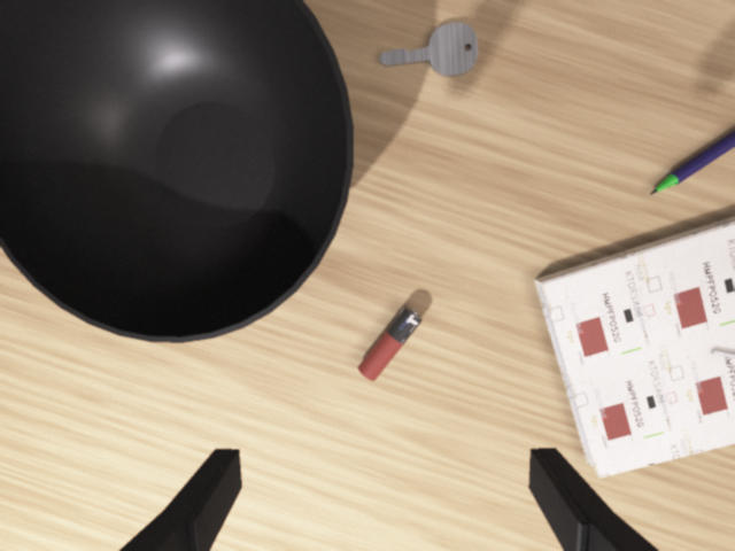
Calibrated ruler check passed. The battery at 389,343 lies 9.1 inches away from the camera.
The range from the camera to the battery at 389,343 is 9.1 inches.
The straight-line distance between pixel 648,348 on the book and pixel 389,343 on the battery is 6 inches.
